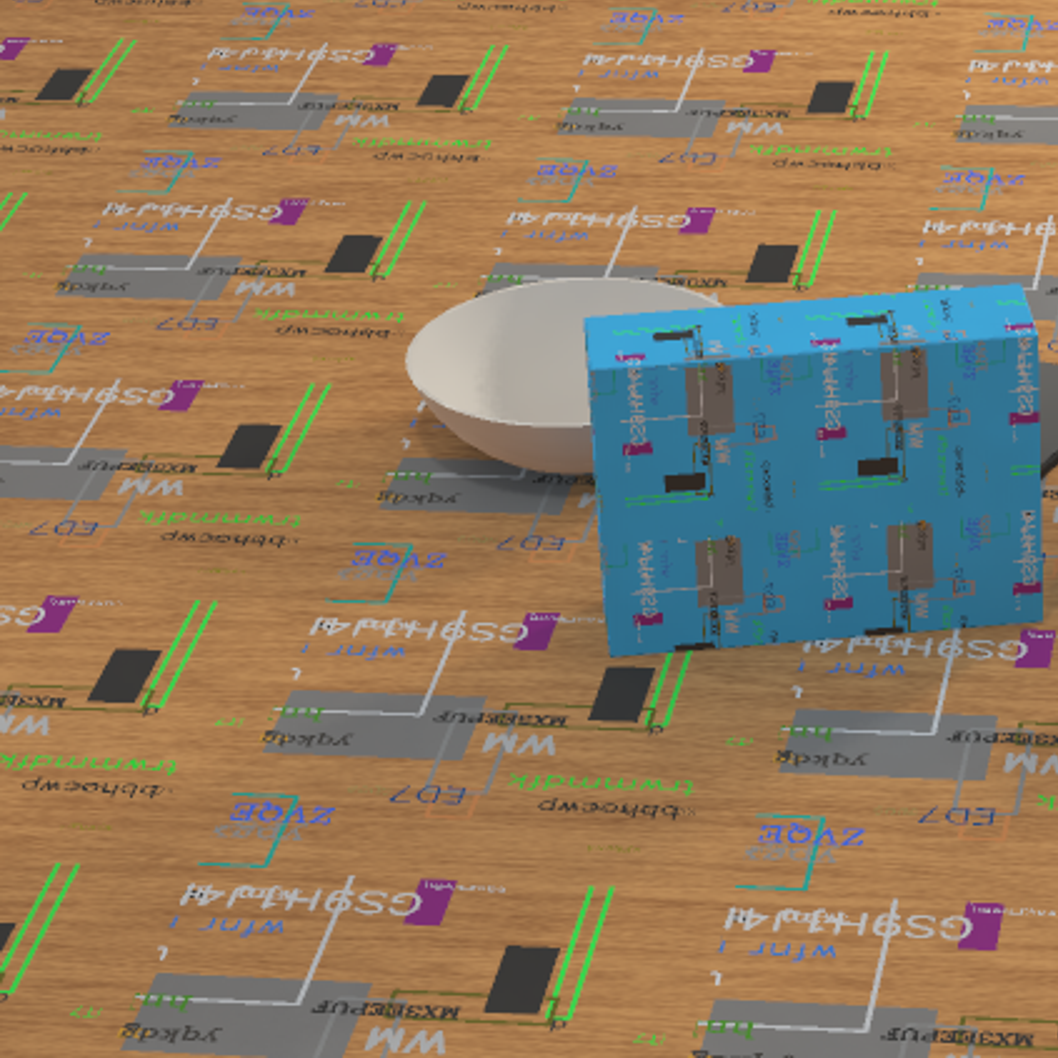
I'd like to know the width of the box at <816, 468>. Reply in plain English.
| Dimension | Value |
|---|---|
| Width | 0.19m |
It's 0.19m, as stated.
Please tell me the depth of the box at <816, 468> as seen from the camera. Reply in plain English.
The depth is 1.96m.
